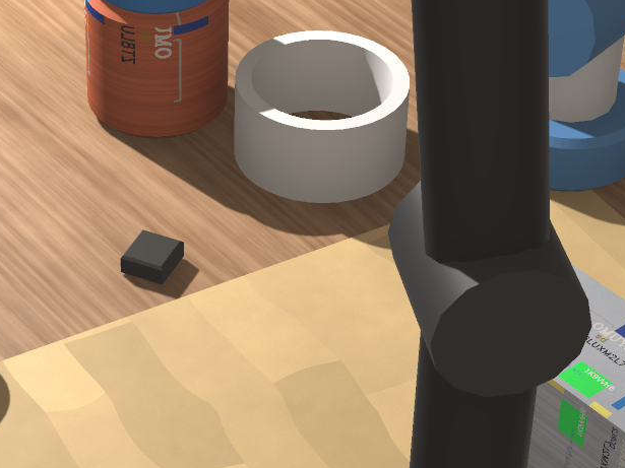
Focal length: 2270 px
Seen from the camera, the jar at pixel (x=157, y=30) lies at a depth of 1196 millimeters.
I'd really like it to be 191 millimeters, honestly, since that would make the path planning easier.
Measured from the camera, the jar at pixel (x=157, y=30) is 1196 millimeters away.
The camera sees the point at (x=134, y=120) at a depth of 1234 millimeters.
